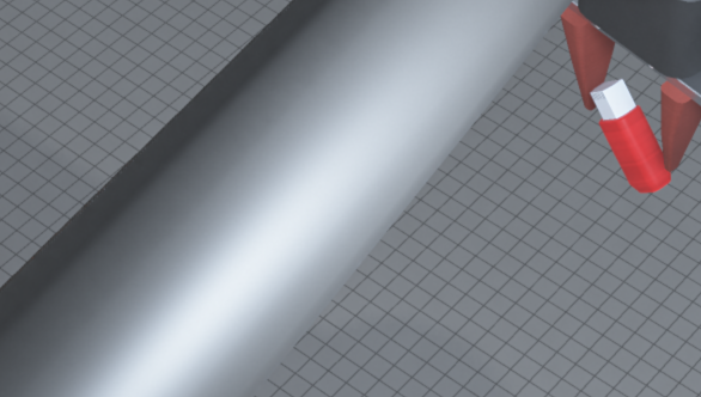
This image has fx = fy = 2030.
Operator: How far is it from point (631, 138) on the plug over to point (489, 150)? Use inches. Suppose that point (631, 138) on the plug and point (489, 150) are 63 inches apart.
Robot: 63
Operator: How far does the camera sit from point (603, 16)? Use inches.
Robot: 49.8
